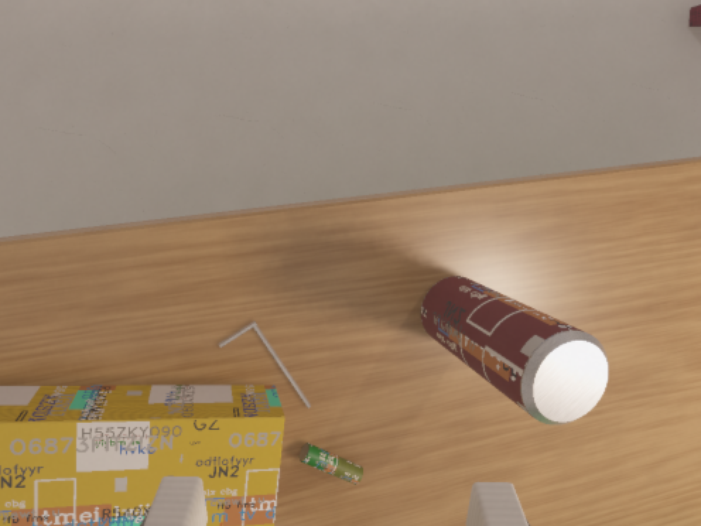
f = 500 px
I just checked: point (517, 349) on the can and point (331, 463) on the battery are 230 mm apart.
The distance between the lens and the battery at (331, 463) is 481 mm.
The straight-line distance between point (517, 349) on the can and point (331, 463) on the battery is 230 mm.
